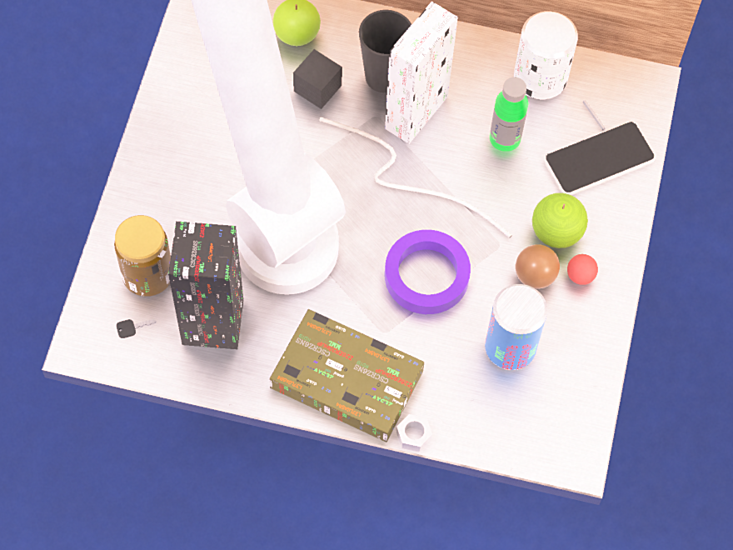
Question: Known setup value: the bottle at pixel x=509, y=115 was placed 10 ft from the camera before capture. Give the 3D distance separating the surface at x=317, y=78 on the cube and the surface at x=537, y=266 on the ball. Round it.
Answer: approximately 2 ft

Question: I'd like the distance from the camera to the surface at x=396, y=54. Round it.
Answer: approximately 10 ft

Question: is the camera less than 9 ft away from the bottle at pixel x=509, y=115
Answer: no

